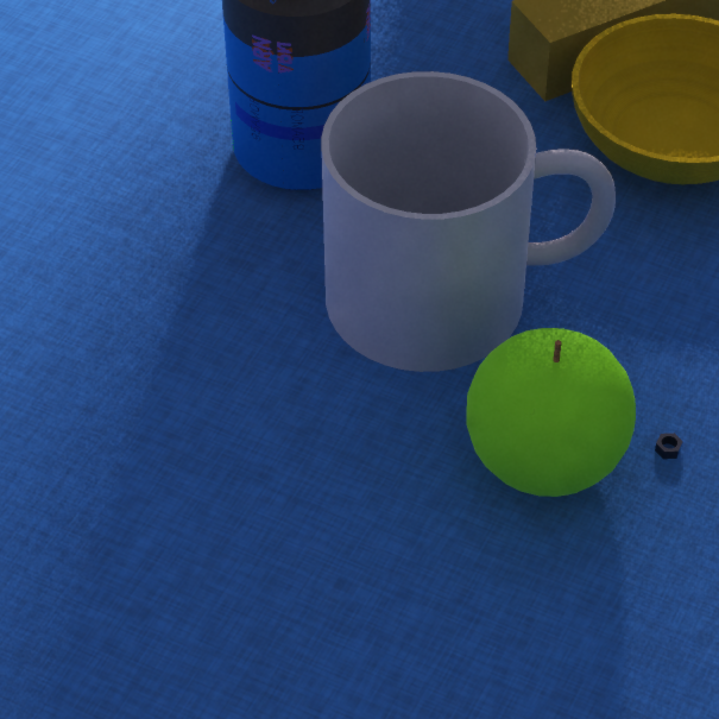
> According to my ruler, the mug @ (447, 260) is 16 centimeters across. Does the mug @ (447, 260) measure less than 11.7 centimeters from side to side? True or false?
false
